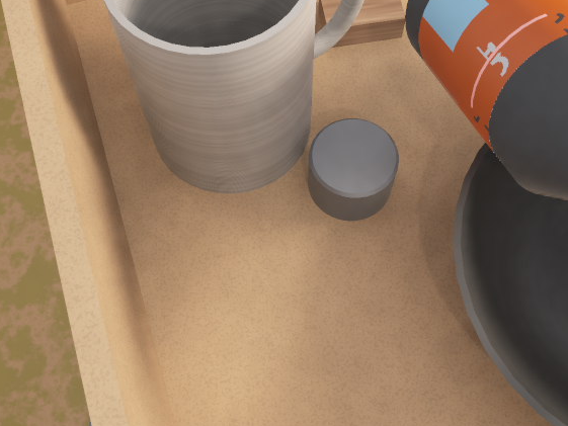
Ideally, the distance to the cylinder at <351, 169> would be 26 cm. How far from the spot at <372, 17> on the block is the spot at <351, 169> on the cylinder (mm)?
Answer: 96
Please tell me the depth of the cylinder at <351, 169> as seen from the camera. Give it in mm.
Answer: 327
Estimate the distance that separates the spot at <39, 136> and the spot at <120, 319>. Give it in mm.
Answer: 65
